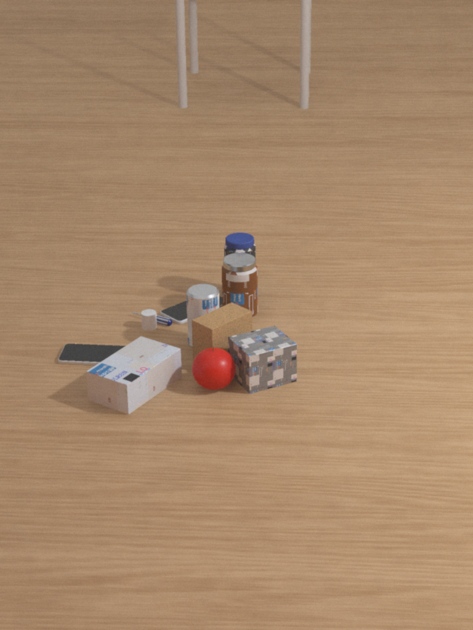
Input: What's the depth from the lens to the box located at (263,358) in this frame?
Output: About 2.49 meters.
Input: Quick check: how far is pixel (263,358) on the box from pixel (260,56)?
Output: About 2.34 meters.
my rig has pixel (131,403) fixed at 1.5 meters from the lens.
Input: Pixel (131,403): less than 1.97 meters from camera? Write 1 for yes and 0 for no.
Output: 1
